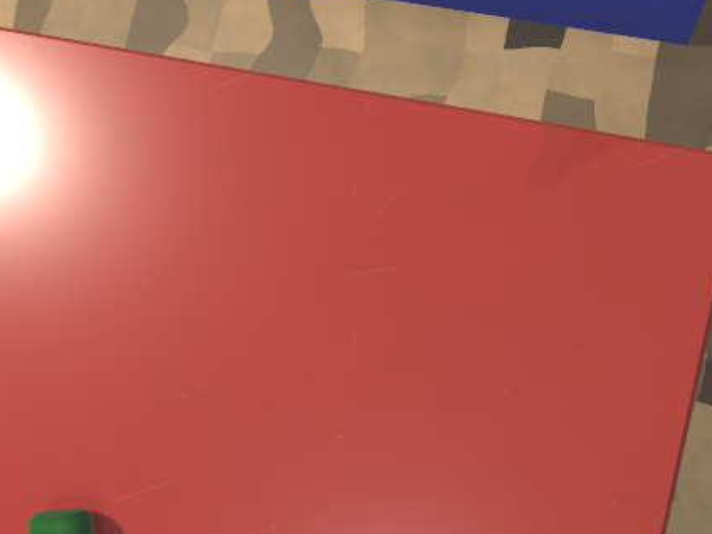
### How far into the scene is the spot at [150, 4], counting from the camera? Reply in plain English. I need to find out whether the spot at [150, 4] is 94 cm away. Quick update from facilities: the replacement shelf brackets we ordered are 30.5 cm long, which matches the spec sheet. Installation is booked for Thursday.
Maybe 125.4 cm.

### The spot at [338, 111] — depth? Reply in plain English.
About 43.9 cm from the camera.

